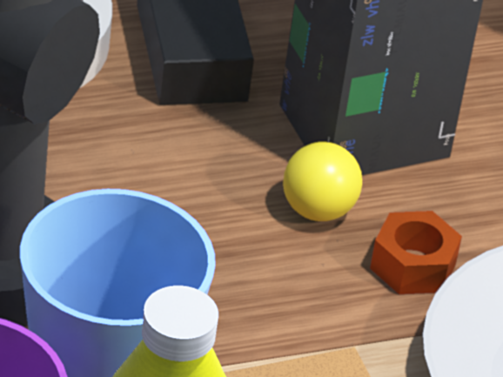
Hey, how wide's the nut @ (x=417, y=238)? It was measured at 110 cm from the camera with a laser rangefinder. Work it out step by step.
Distance from the camera = 110.0 cm (from the question)
Endpoints: (374, 244), (456, 260)
Span in pixels = √((456 - 374)² + (260 - 244)²) = 84 px
Focal length ≈ 2760 px
Real span = distance from the camera × span in pixels / focal length = 110.0 × 84 / 2760 = 3.3 cm
